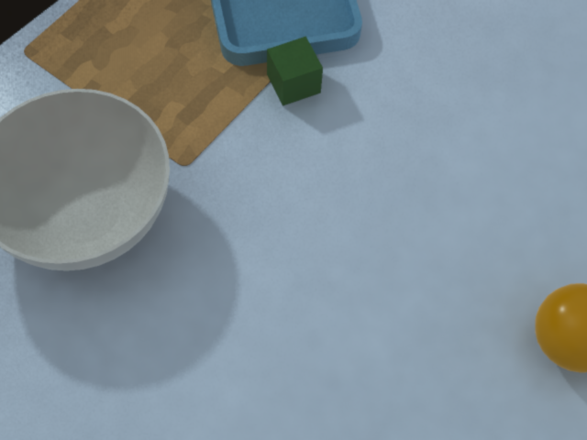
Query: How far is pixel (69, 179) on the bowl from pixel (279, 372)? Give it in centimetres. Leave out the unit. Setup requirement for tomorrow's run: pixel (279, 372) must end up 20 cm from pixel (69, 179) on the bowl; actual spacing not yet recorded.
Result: 25.1
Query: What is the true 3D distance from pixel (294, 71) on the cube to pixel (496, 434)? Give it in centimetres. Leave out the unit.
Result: 34.7
